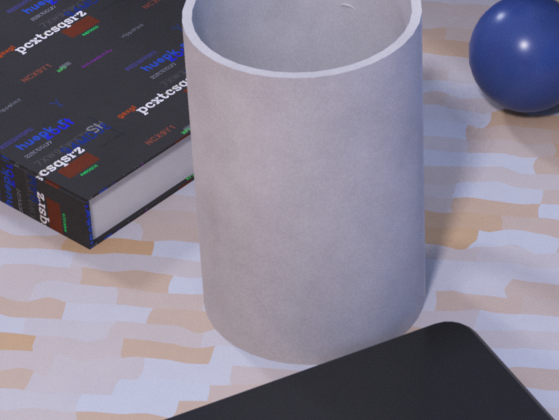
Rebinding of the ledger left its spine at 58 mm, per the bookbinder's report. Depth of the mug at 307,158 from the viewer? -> approx. 813 mm
